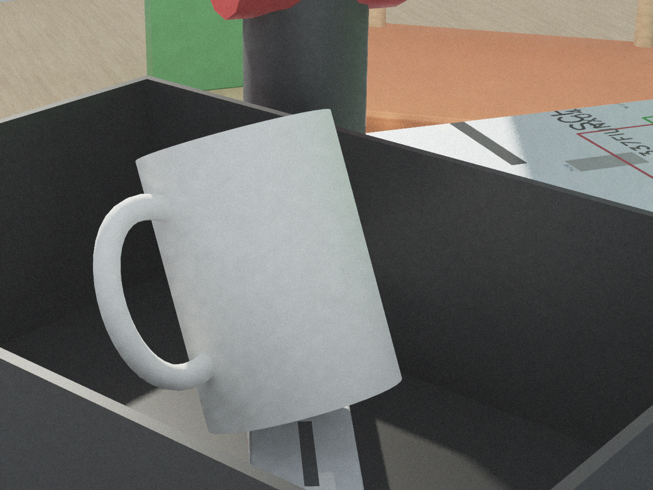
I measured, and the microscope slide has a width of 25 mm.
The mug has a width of 107 mm.
